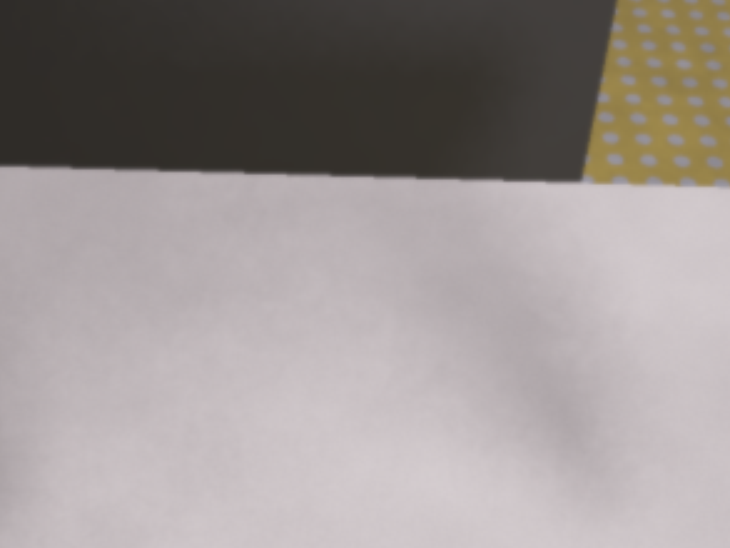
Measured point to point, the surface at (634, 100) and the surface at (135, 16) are 90 cm apart.
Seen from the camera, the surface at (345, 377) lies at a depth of 23 cm.
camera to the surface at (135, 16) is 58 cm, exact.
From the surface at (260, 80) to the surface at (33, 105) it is 12 cm.
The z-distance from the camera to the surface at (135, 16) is 58 cm.
